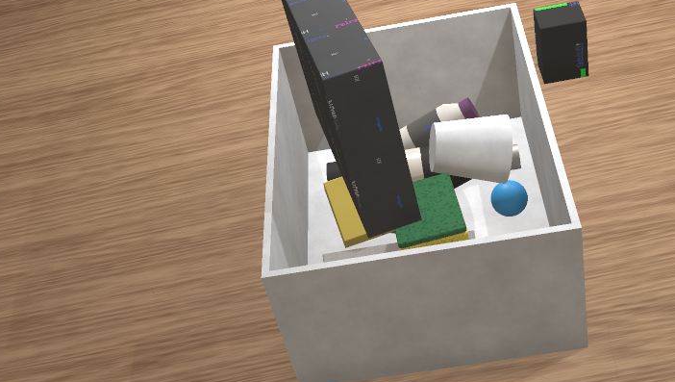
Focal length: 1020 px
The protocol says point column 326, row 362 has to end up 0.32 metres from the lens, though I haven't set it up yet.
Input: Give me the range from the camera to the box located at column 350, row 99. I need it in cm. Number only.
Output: 94.1
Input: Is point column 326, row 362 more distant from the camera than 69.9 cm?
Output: yes
